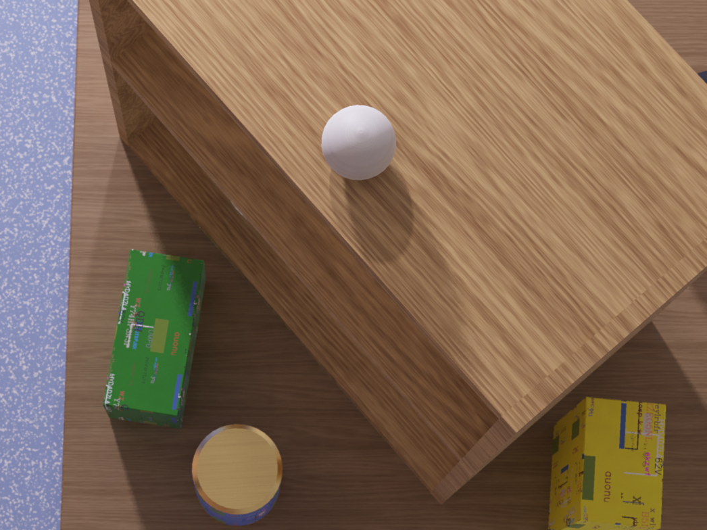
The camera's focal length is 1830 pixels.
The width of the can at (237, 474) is 7.3 centimeters.
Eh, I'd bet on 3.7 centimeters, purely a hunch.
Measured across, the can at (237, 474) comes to 7.3 centimeters.
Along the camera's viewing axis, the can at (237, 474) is 149.2 centimeters out.
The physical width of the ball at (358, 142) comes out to 4.7 centimeters.
